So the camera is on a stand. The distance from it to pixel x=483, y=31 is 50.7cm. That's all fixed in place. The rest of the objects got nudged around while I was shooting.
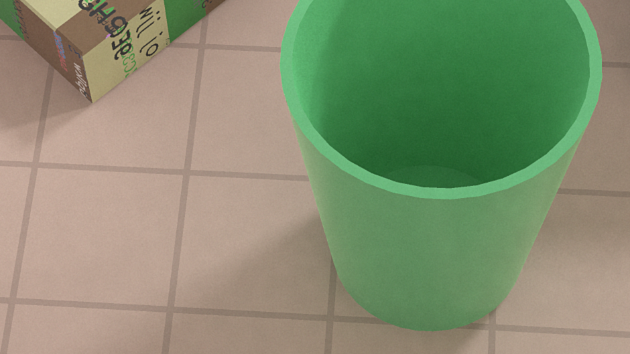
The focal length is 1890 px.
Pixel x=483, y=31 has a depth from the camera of 50.7cm.
